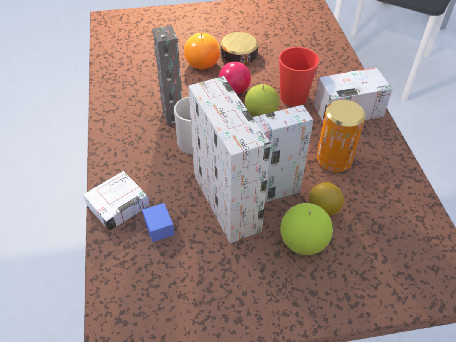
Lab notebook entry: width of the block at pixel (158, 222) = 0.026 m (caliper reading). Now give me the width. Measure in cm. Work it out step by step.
Physical size = 2.6 cm, as given
So the width is 2.6 cm.
